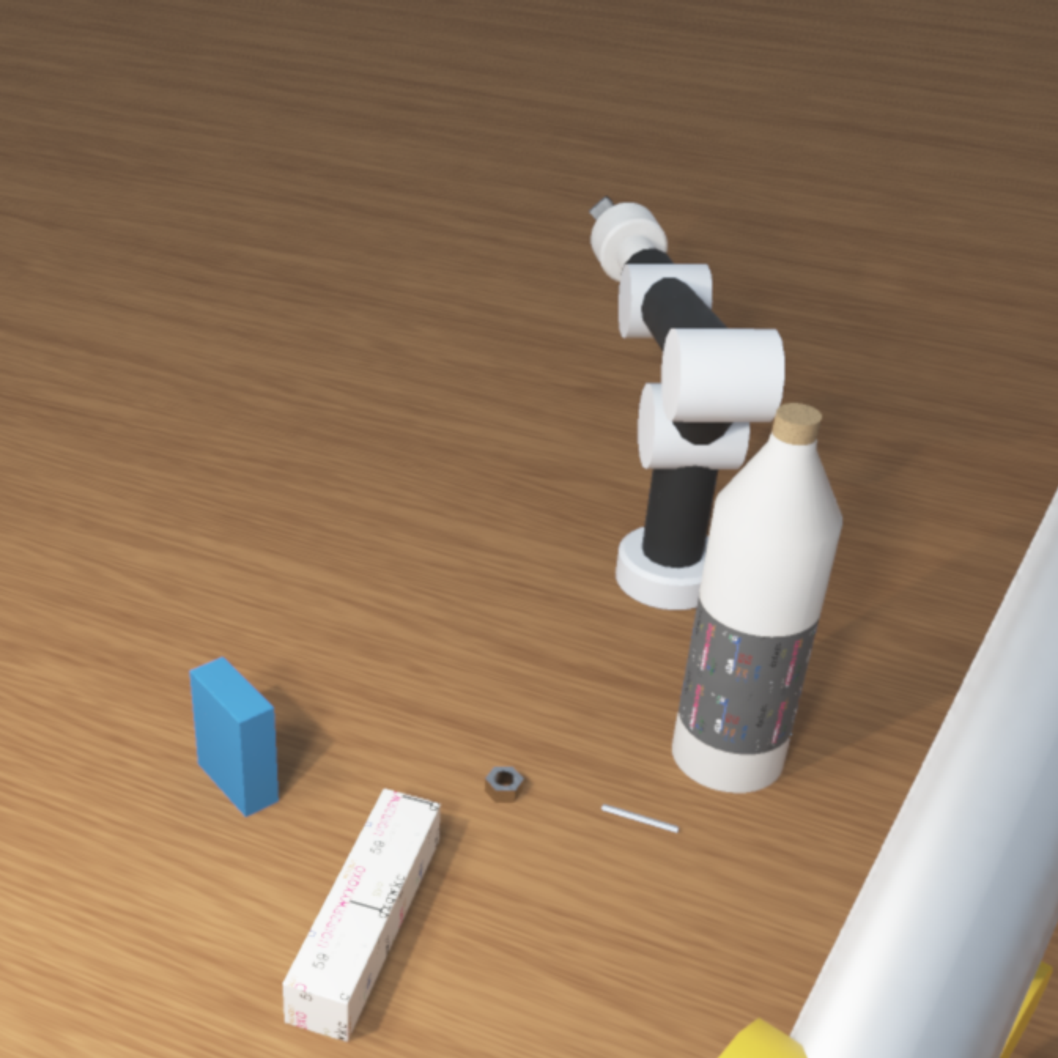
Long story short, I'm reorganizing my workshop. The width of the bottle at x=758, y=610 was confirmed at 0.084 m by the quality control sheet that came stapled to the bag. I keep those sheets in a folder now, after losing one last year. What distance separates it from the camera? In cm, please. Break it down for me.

Actual span = 8.4 cm (given)
Edges: (701, 582), (819, 611)
Span in pixels = √((819 - 701)² + (611 - 582)²) = 122 px
Focal length ≈ 1440 px
Depth = focal length · actual span / span in pixels = 1440 · 8.4 / 122 = 99.1 cm
